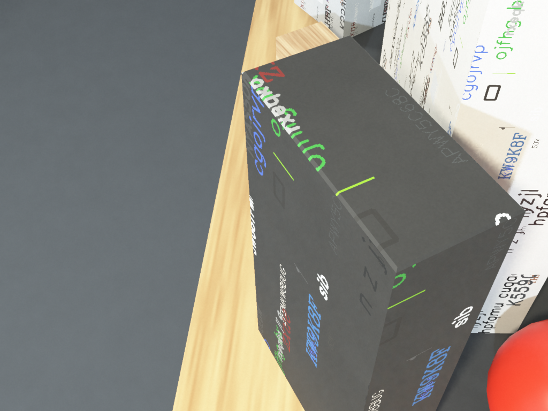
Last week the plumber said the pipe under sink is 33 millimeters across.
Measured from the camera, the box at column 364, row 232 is 156 millimeters away.
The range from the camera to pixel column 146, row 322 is 1331 millimeters.
